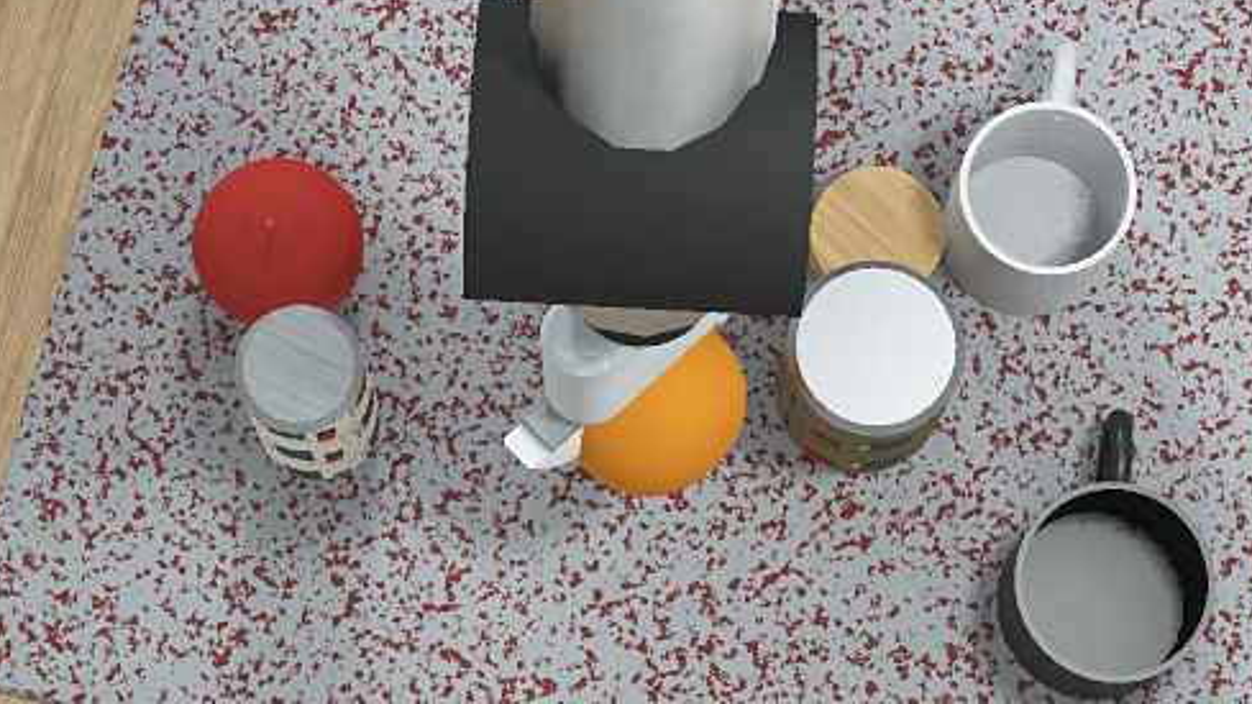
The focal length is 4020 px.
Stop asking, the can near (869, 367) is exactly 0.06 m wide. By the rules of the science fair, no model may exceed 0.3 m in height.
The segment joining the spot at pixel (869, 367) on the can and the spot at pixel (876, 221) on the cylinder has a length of 0.1 m.
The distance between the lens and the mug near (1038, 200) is 1.5 m.
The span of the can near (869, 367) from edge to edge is 0.06 m.
